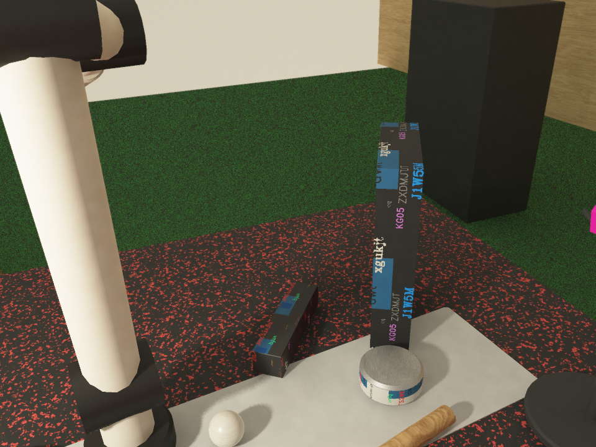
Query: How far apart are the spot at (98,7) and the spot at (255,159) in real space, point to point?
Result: 272.8 cm
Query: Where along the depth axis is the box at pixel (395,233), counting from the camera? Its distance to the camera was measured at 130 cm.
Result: 130 cm
